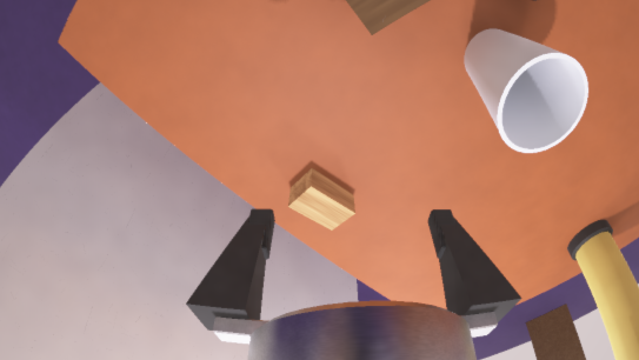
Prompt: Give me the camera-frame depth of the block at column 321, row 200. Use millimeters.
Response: 281

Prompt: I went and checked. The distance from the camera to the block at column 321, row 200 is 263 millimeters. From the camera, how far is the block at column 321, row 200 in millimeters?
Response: 263

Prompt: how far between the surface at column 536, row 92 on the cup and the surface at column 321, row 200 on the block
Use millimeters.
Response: 191

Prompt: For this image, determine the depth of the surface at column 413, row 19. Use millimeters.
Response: 181

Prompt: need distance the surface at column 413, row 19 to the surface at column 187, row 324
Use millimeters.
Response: 461

